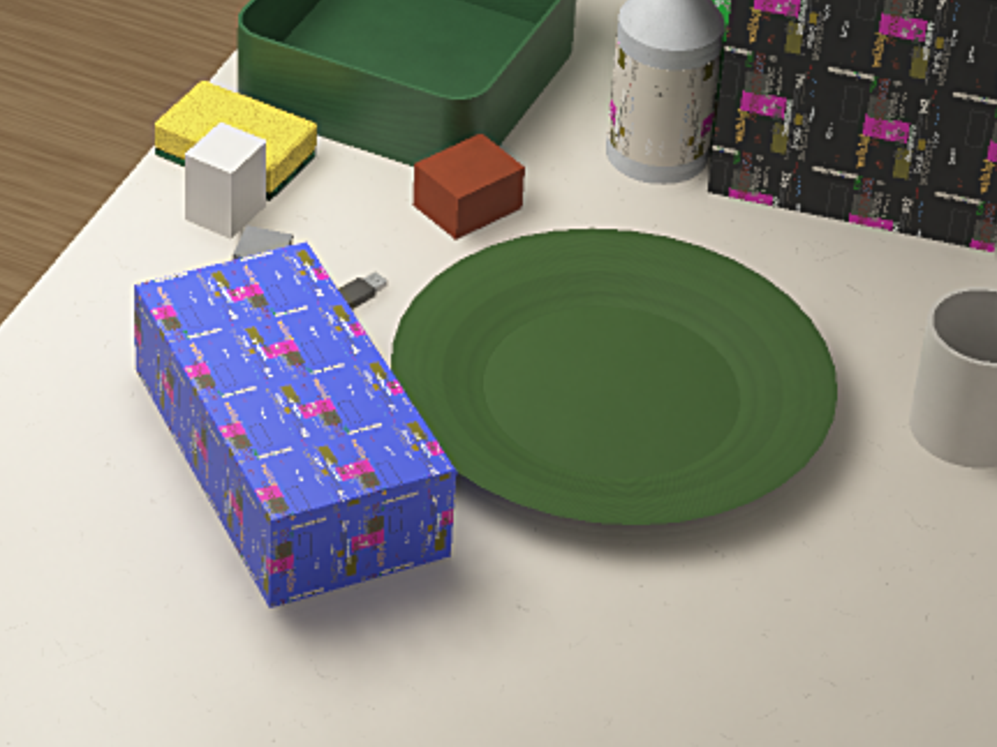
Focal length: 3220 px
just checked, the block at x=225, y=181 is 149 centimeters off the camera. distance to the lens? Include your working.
Distance from the camera = 149.0 cm (given)
No estimate is needed, so the answer is 149.0 cm.
